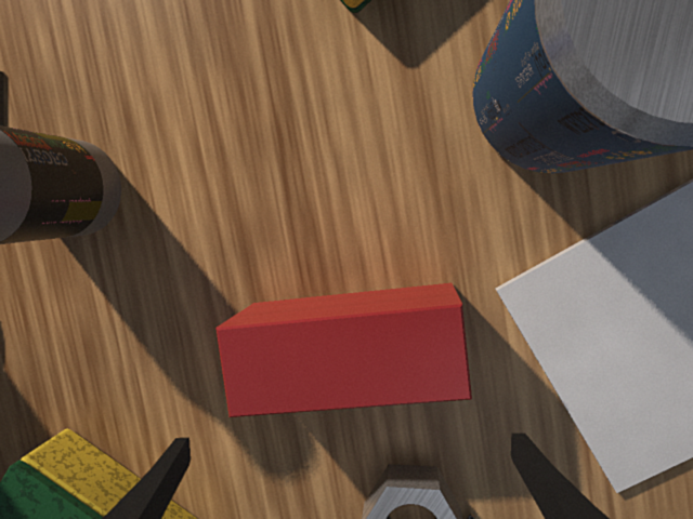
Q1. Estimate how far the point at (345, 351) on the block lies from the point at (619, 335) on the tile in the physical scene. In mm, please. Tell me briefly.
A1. Around 119 millimeters.

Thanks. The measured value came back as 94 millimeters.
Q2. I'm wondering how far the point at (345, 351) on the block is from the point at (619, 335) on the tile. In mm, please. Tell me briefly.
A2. From what you told me, 94 millimeters.

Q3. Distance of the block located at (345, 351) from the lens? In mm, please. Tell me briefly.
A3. 154 millimeters from the camera.

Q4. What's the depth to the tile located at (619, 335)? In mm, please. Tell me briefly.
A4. That's 179 millimeters.

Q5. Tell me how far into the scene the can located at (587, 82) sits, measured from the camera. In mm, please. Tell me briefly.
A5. The camera is 87 millimeters from the can located at (587, 82).

